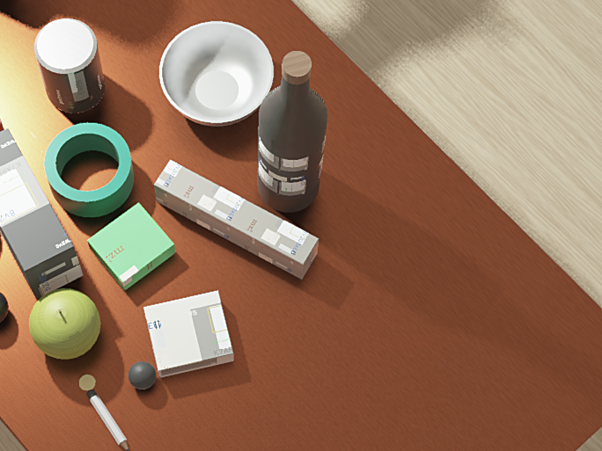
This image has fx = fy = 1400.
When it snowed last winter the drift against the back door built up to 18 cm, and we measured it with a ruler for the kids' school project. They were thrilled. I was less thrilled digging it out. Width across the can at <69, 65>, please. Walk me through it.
Distance ≈ 165.9 cm
Edges: (40, 71), (100, 59)
Span in the image = sqrt((100 - 40)^2 + (71 - 59)^2) = 61 px
Physical span = distance * span in the image / focal length = 165.9 * 61 / 1400 = 7.2 cm
